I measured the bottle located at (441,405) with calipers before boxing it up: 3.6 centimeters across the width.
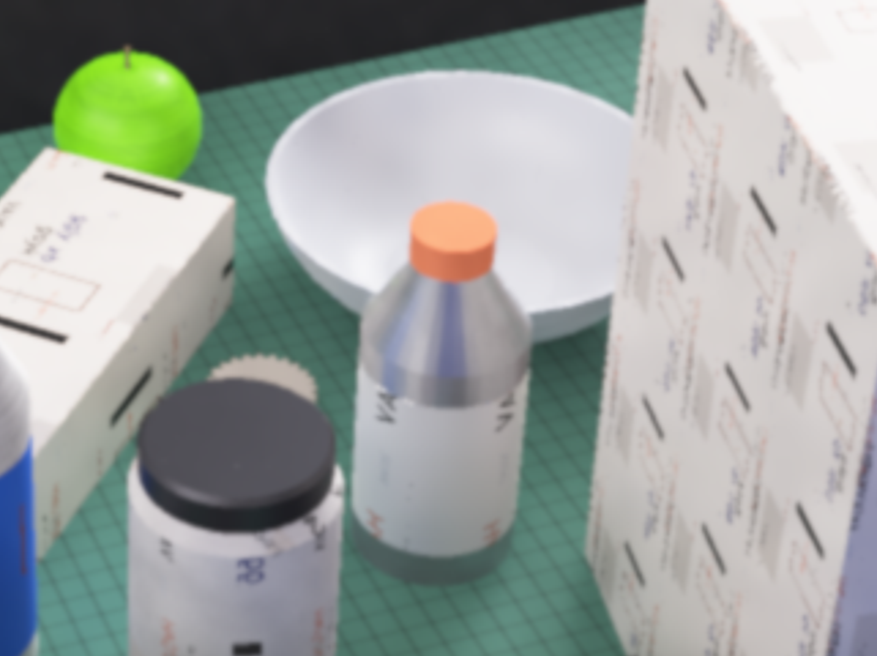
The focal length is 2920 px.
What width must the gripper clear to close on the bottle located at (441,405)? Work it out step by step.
Real span ≈ 3.6 cm, as given
Answer: 3.6 cm
